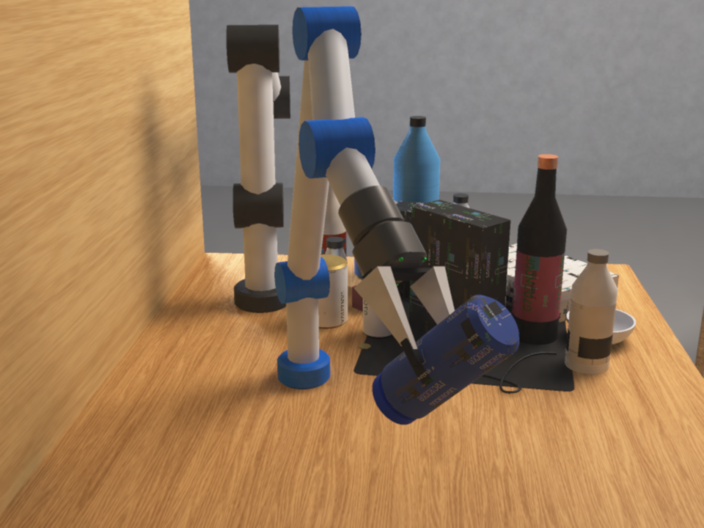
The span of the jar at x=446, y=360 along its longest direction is 15.6 cm.
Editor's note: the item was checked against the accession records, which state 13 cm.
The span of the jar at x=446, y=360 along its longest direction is 13 cm.
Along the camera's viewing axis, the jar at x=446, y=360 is 62.4 cm out.
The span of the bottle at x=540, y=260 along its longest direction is 25.6 cm.
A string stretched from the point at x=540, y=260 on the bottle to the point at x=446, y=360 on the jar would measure 51.4 cm.
